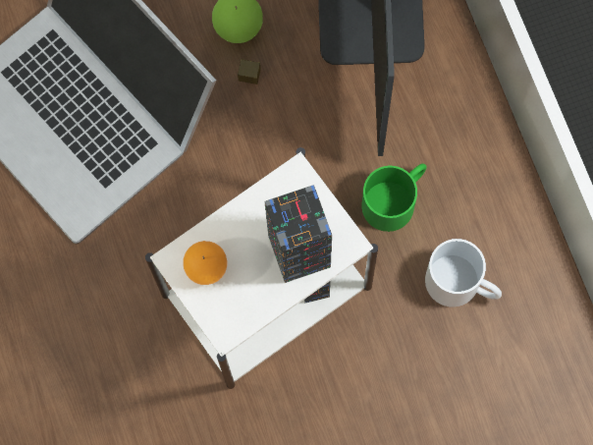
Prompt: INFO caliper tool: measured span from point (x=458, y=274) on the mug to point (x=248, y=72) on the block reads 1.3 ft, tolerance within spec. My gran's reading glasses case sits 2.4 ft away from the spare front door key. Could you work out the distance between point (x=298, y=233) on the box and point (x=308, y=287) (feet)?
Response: 0.6

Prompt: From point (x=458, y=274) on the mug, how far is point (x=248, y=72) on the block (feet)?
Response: 1.3

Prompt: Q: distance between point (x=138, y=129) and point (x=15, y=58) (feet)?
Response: 0.7

